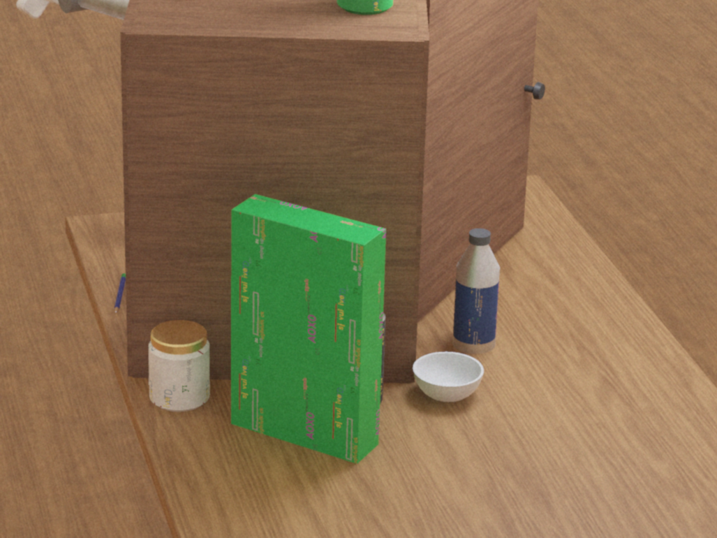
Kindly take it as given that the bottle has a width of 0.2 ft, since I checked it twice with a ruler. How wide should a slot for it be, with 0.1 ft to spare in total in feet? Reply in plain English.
That would be 0.3 ft.
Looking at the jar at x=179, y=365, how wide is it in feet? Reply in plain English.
0.3 ft wide.
